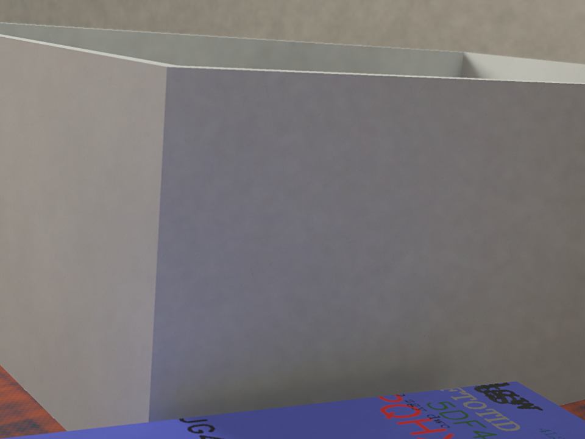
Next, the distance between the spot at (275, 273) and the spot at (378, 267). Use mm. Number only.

38

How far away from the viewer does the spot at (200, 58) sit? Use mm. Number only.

581

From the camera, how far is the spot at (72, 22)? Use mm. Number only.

4414

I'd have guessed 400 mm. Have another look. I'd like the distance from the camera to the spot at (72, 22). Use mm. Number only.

4414

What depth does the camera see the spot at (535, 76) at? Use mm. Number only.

649

